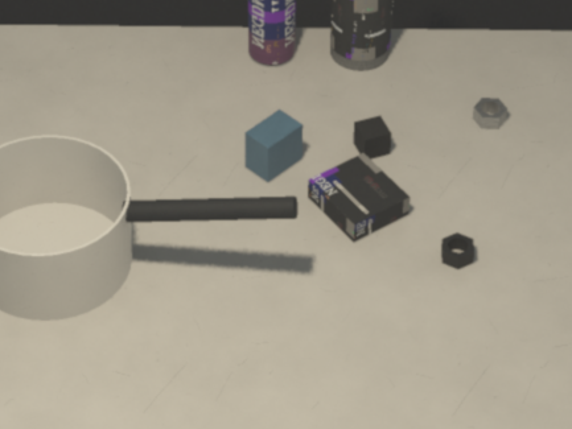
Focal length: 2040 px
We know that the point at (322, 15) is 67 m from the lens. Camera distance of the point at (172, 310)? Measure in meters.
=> 2.03 m
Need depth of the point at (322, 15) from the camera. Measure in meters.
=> Roughly 2.75 m. The 67 m figure must have the wrong number or unit.
